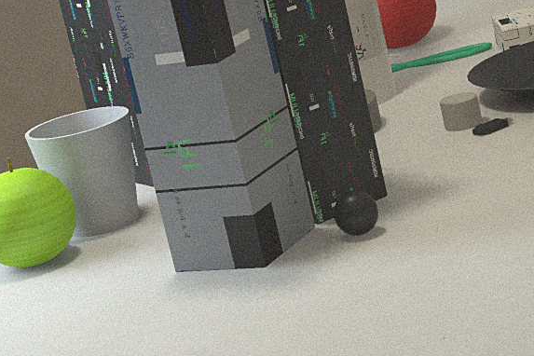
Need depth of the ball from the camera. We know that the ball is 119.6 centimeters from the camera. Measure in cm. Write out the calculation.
Depth ≈ 119.6 cm, as given
So the depth is 119.6 cm.
